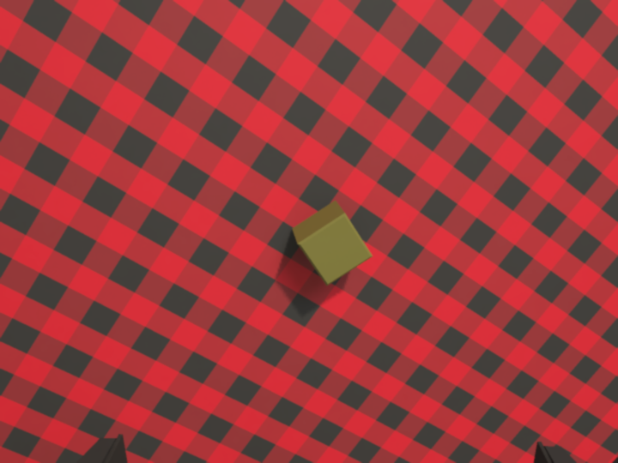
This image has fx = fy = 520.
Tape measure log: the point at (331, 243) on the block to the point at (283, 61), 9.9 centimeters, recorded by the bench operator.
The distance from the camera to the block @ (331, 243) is 27.7 centimeters.
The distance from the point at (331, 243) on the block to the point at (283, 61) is 9.9 centimeters.
